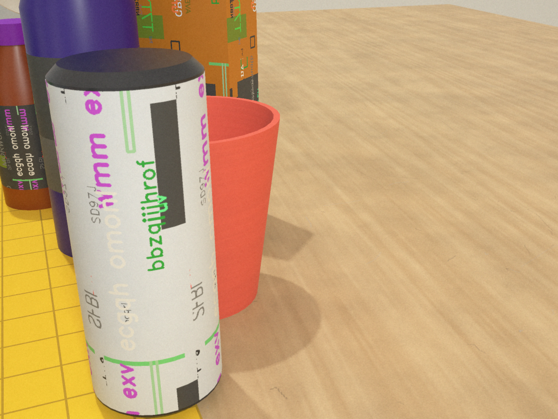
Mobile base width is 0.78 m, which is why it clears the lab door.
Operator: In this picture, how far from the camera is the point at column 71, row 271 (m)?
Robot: 0.365
